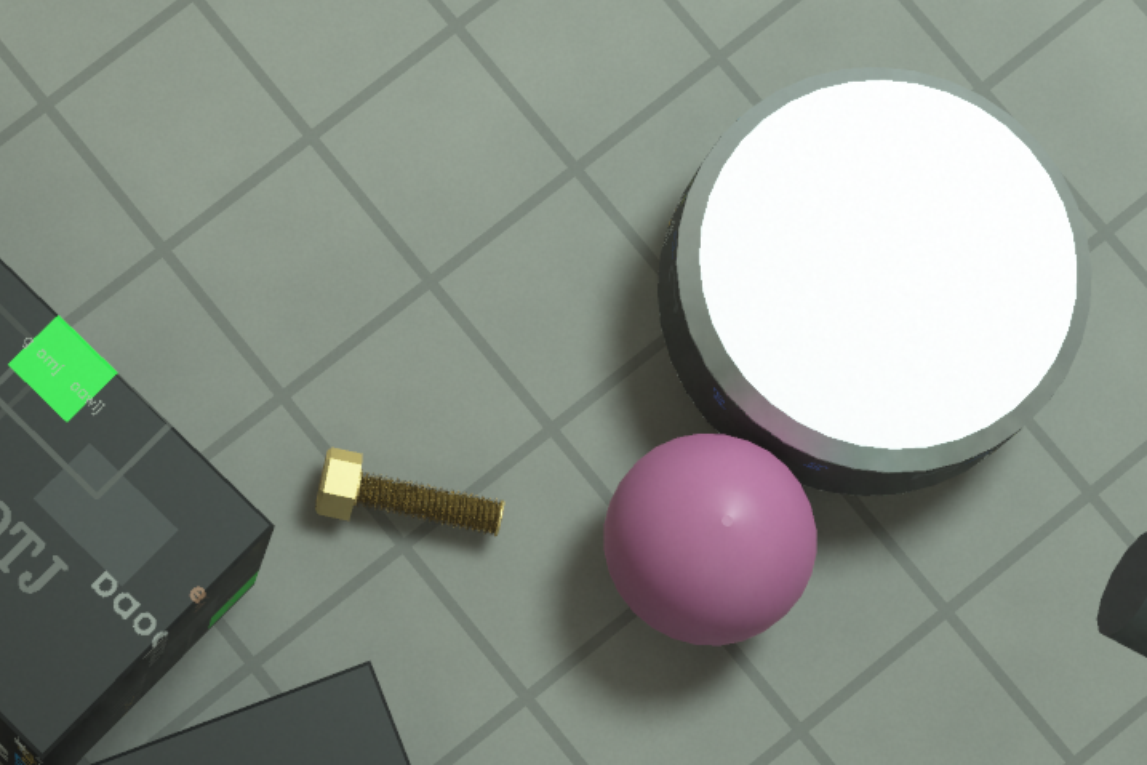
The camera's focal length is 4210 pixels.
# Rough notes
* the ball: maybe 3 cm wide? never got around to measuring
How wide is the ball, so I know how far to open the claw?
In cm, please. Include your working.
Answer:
Depth ~ 84.3 cm
Endpoints: (603, 539), (815, 539)
Apparent size = 815 - 603 = 212 px
Actual size = depth * apparent size / focal length = 84.3 * 212 / 4210 = 4.2 cm
